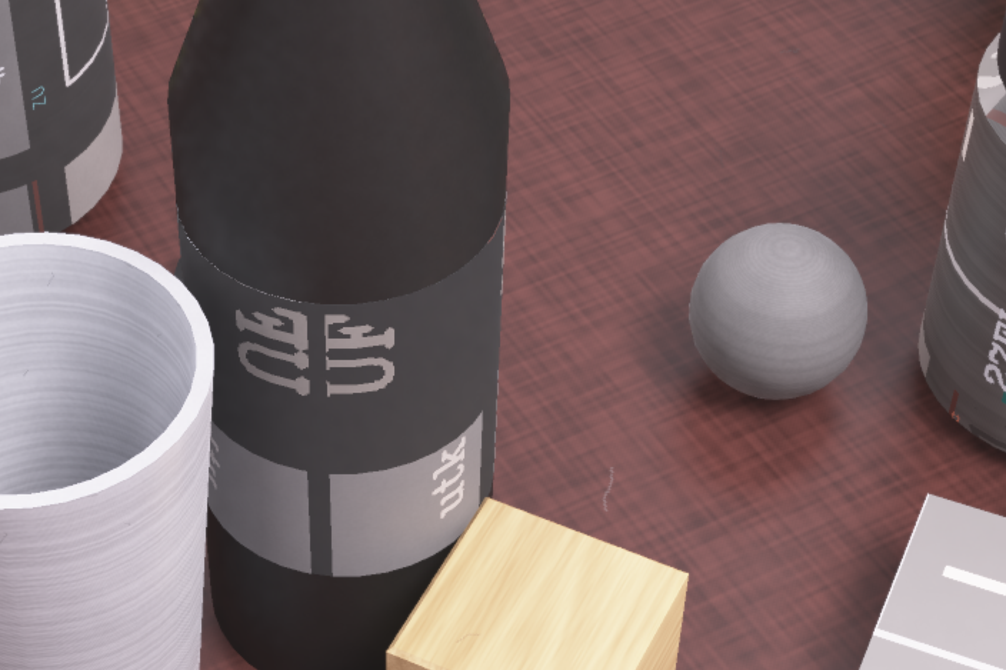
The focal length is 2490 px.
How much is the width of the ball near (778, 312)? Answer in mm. 39 mm
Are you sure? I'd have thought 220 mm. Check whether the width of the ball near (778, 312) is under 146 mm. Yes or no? yes
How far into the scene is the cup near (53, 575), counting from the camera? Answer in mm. 424 mm
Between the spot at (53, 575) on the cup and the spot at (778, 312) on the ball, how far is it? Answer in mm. 196 mm
